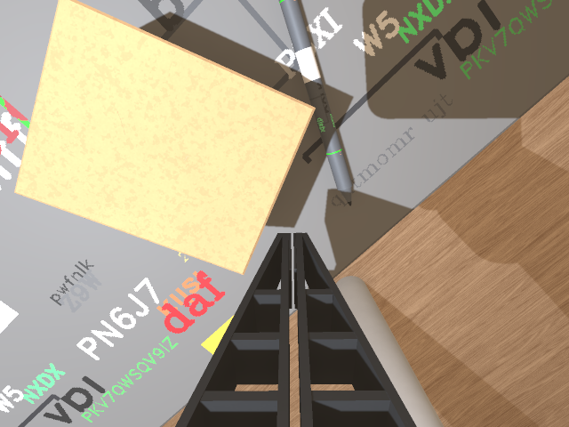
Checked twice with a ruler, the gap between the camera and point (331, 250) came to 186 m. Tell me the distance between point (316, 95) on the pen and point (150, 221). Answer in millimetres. 87 millimetres
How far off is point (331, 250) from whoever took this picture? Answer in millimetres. About 186 millimetres, going by the photo. Is 186 m a typo?
